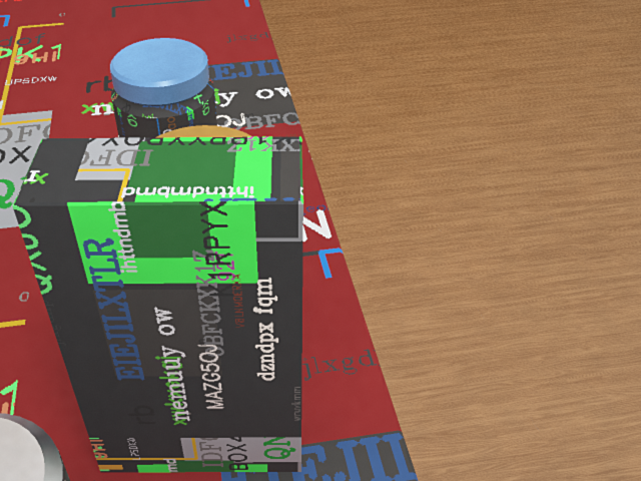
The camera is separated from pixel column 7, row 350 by 0.4 meters.
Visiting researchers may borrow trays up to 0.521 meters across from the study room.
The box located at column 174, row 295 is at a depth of 0.267 meters.
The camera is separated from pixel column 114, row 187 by 0.244 meters.
